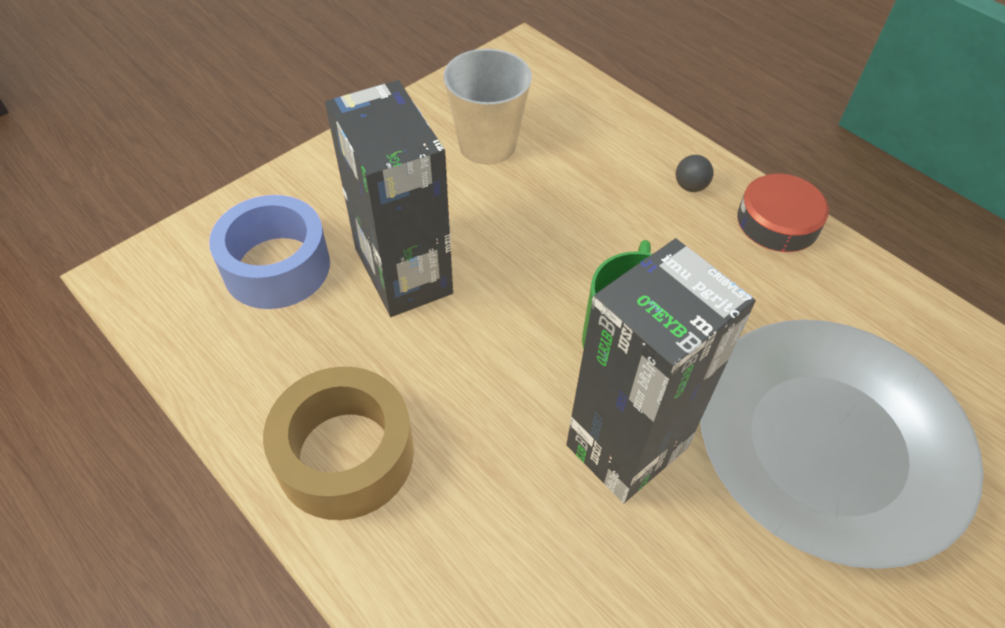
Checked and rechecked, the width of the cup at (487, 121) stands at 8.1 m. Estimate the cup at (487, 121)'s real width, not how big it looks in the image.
8.1 m can't be right. It looks like about 8.1 cm.
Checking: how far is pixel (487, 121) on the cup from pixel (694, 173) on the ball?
22.1 cm.
